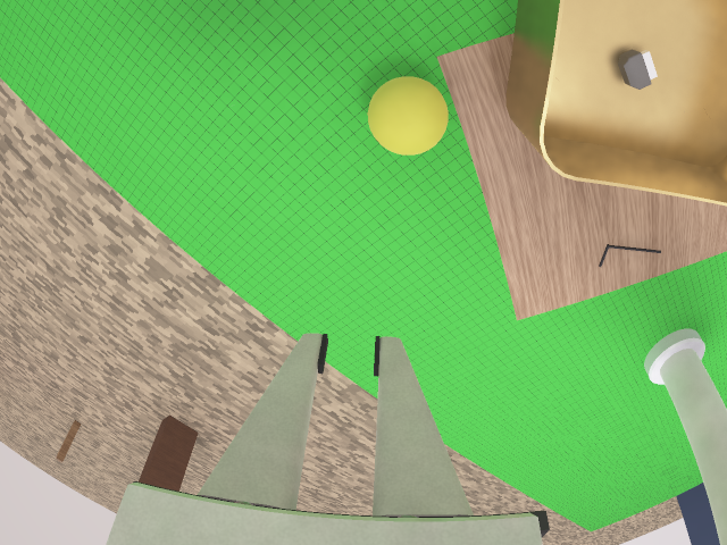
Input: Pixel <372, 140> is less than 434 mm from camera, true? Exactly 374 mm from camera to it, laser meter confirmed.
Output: yes
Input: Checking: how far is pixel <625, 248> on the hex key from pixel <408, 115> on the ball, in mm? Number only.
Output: 305
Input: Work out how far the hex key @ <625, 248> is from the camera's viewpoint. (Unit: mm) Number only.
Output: 416
